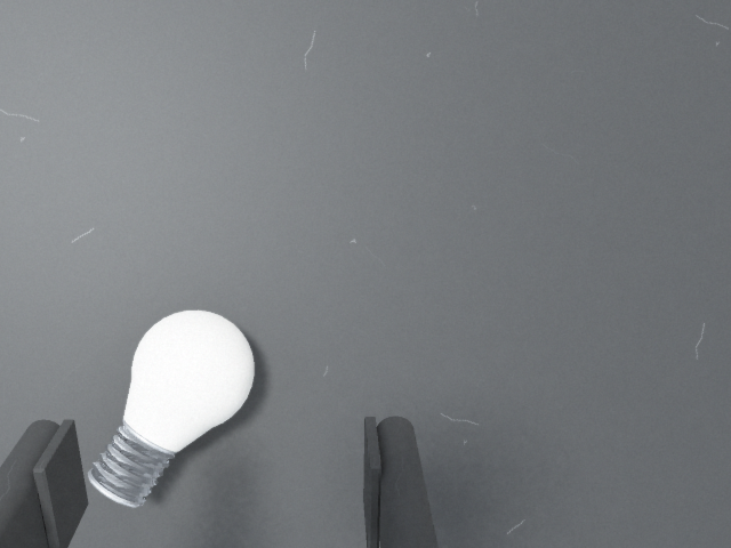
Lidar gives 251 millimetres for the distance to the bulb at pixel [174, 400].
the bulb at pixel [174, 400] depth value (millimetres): 251
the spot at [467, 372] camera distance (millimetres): 323
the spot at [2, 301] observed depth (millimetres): 281
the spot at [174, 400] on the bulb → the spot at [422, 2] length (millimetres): 213
